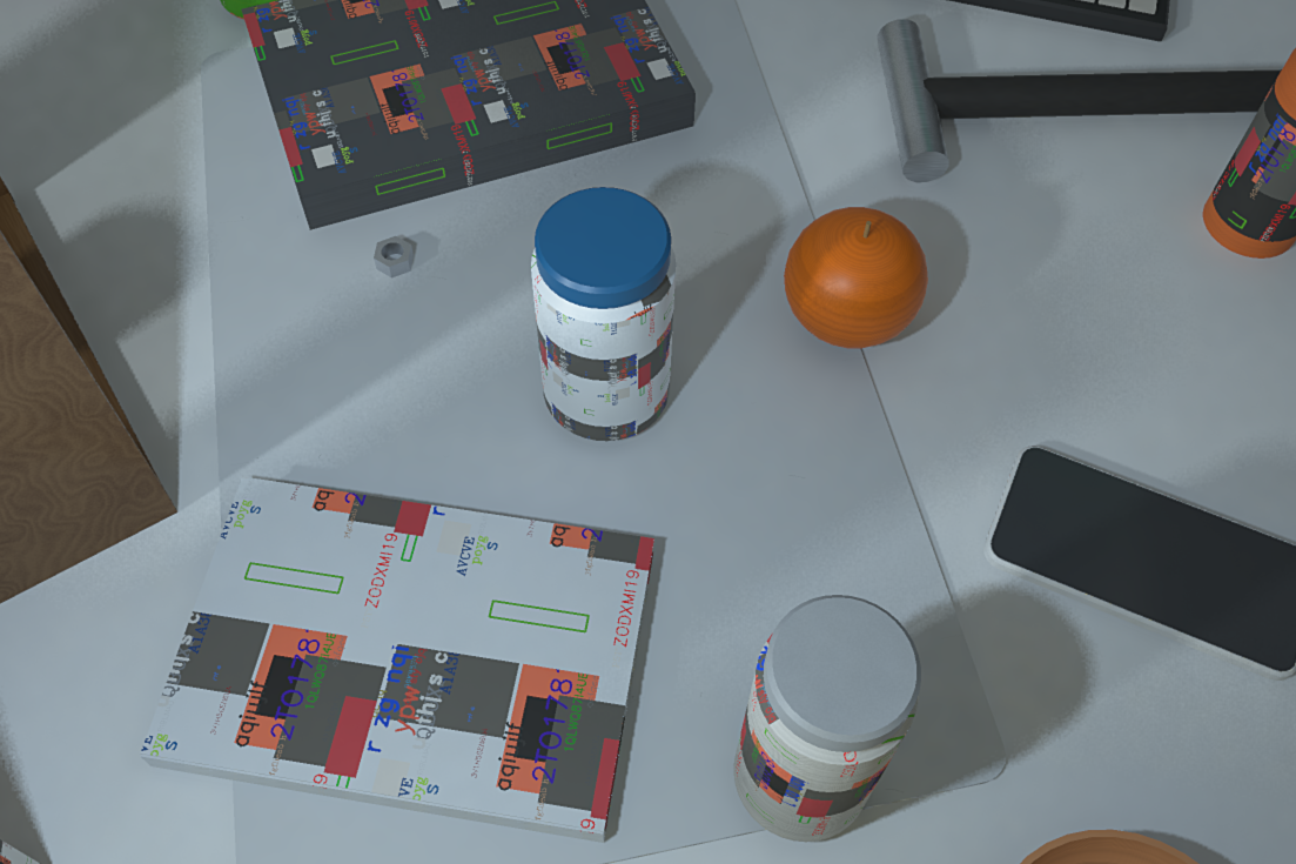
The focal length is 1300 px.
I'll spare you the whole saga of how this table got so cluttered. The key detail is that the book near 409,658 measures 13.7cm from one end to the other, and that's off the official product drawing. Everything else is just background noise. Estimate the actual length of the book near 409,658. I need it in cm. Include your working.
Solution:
Actual span = 13.7 cm (from the question)
So the length is 13.7 cm.
